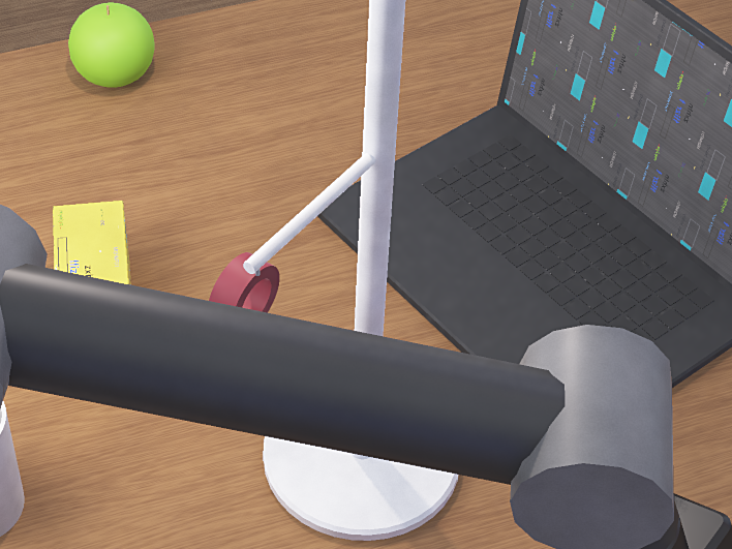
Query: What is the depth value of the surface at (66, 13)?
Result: 3003 millimetres
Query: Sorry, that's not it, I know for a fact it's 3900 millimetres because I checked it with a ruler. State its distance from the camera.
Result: 3900 millimetres
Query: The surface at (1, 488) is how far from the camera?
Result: 1595 millimetres
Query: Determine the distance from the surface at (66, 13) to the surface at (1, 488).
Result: 2480 millimetres
